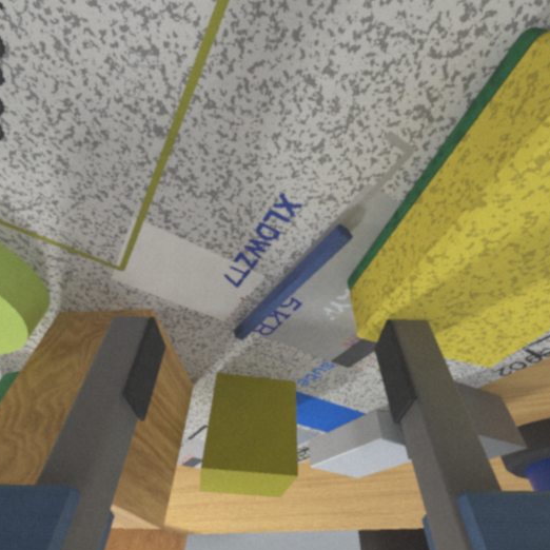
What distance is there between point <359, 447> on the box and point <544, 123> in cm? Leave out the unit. 22.5
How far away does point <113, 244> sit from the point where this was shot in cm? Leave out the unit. 13.1
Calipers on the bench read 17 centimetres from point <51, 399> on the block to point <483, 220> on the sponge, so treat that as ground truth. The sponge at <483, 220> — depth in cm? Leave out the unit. 8.6
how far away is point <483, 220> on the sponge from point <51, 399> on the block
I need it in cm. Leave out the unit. 17
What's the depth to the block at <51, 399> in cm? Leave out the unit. 13.2
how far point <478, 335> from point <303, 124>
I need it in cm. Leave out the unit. 10
